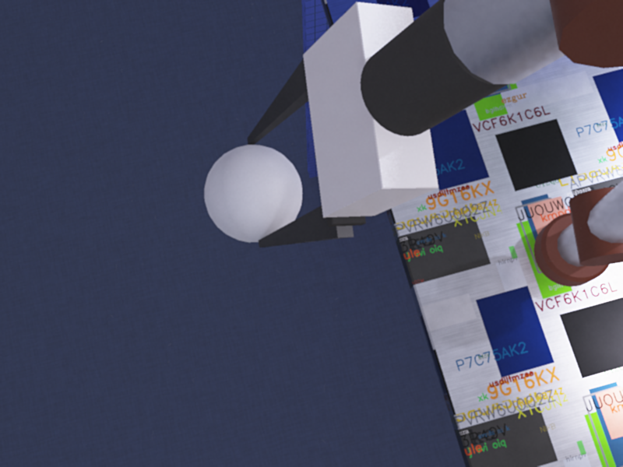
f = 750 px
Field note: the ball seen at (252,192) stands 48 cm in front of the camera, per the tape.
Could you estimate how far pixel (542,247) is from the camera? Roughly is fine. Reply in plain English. Seen from the camera, pixel (542,247) lies at a depth of 79 cm.
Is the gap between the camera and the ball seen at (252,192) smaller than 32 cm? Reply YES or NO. NO.
